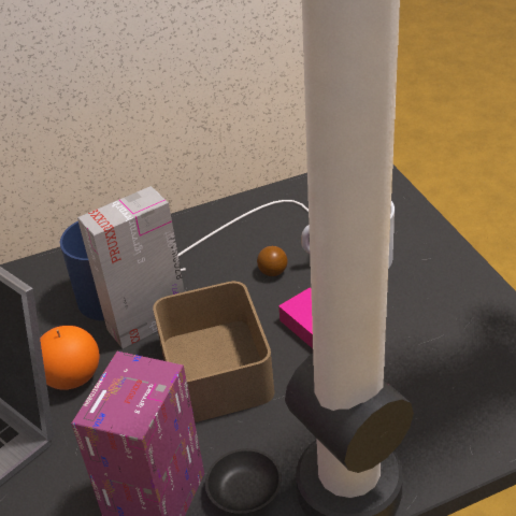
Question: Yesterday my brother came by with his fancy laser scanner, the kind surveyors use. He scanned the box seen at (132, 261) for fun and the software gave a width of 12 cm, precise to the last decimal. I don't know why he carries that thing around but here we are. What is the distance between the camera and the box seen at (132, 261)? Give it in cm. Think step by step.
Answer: Physical size = 12.0 cm (given)
Opposite edges: (93, 278), (177, 256)
Size in pixels = √((177 - 93)² + (278 - 256)²) = 87 px
Focal length ≈ 880 px
Distance = focal length × physical size / size in pixels = 880 × 12.0 / 87 = 121.4 cm
